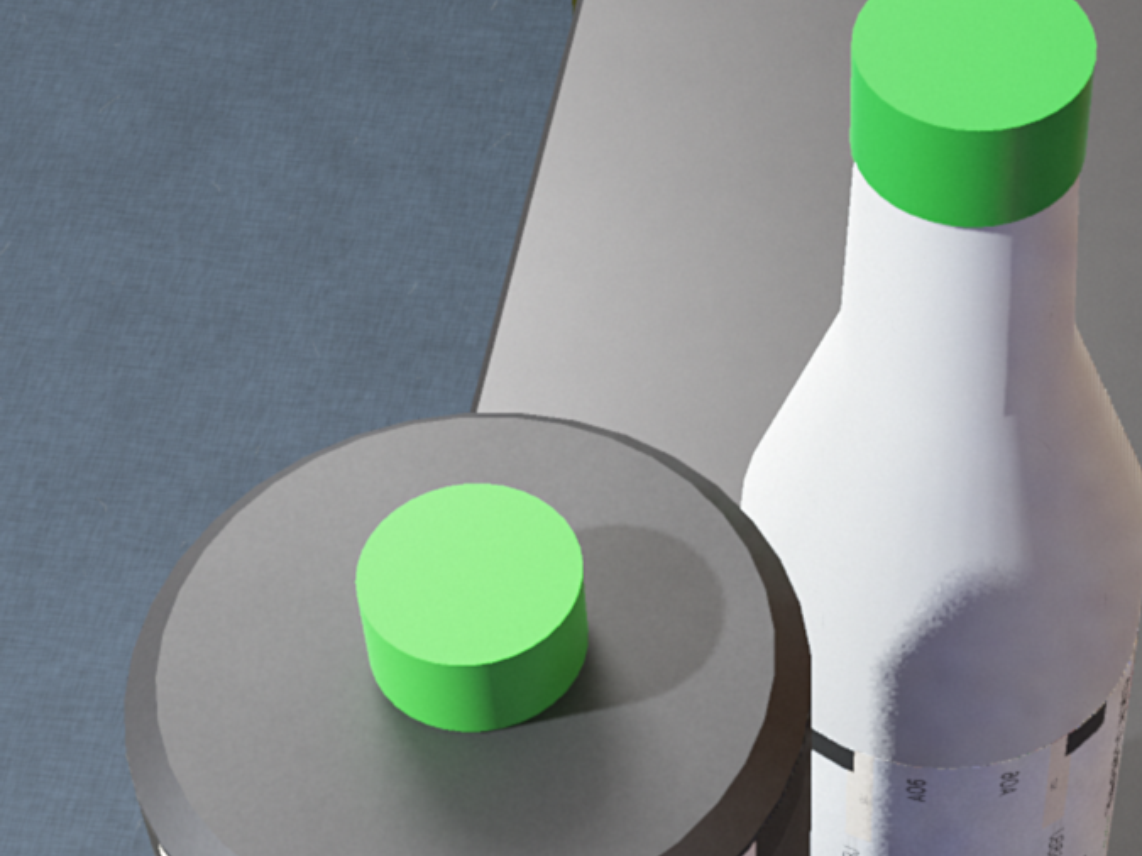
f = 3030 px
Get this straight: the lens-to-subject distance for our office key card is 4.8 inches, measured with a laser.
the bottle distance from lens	16.1 inches
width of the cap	0.9 inches
